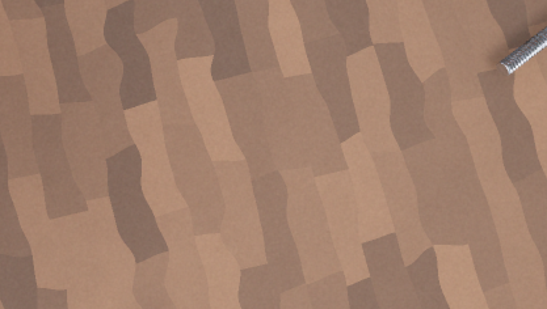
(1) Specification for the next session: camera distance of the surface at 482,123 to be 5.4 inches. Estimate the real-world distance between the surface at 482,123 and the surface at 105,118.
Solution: 5.4 inches
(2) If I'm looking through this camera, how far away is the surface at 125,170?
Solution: 9.4 inches
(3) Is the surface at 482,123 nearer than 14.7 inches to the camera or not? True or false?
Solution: True
